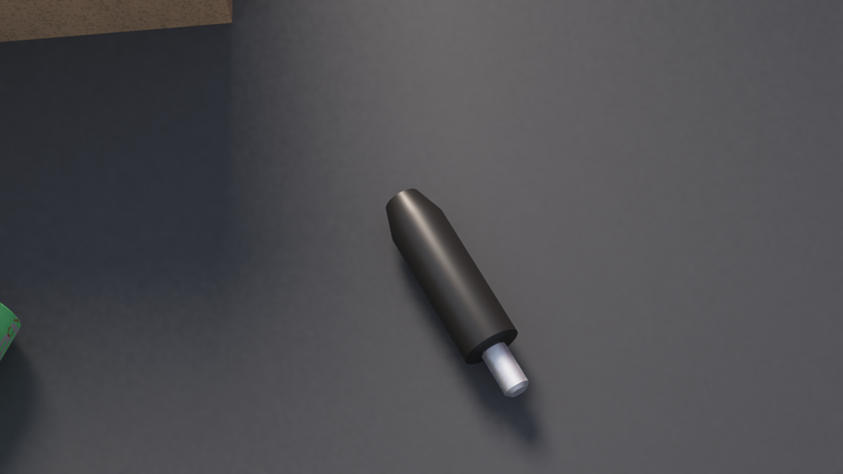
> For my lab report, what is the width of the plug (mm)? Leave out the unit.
12
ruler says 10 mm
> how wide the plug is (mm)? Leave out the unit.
10
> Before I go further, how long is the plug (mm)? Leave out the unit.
41
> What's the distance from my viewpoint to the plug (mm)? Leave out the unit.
211
